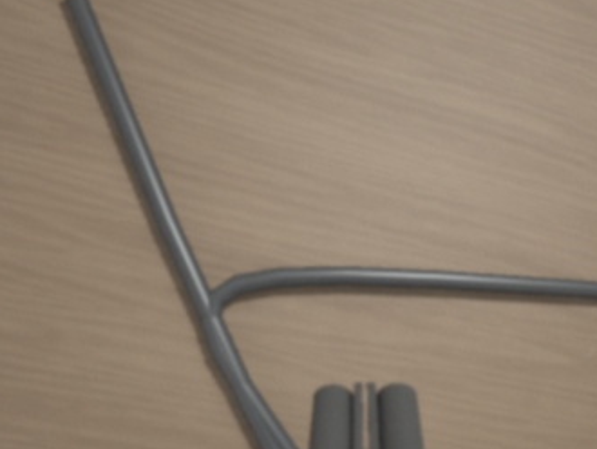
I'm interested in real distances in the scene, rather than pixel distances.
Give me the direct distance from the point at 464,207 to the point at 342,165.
approximately 4.6 cm
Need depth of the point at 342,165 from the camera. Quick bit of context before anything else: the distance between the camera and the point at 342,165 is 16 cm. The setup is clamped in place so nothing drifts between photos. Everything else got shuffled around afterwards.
16 cm
